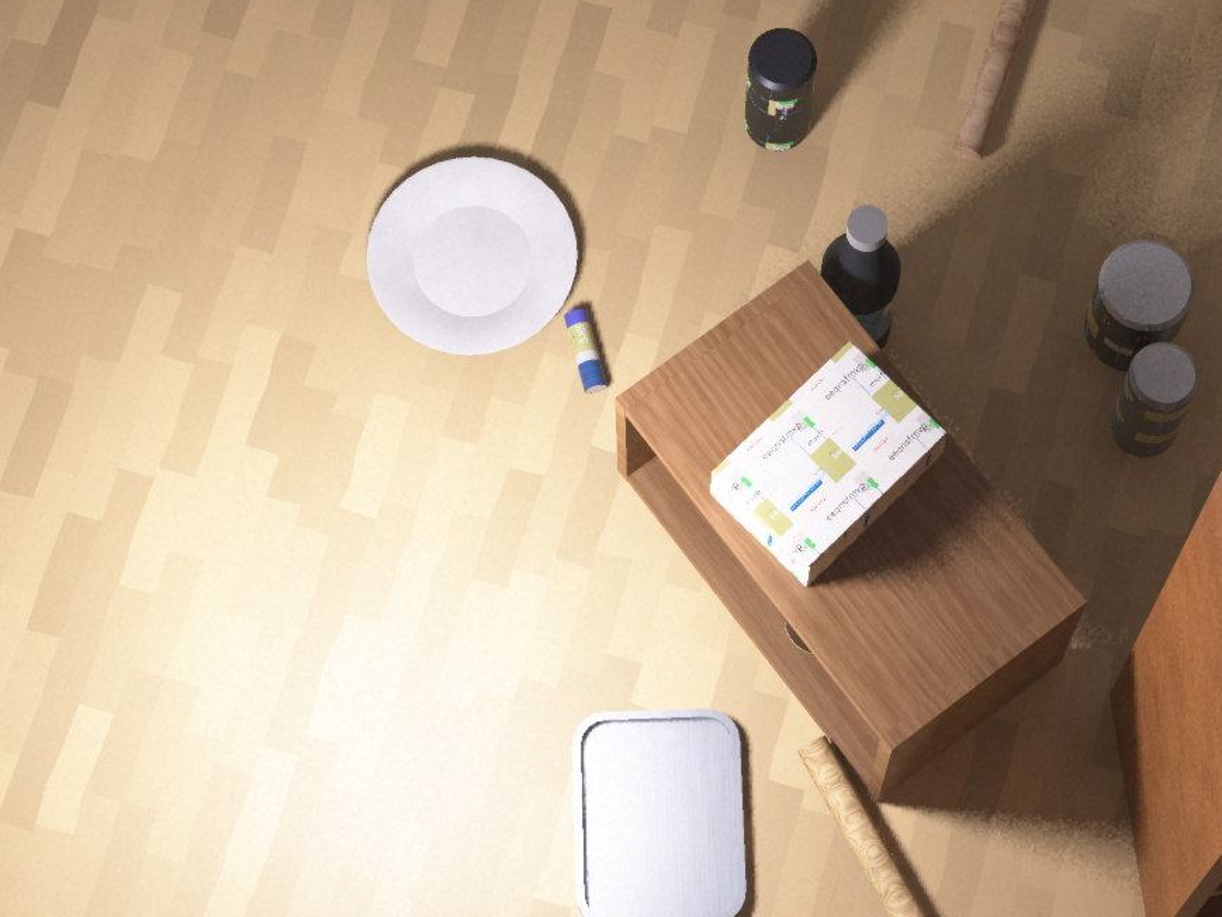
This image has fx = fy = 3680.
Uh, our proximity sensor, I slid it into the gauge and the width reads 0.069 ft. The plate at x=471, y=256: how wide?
Maybe 0.5 ft.
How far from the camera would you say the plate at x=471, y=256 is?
Looks like 9.6 ft.
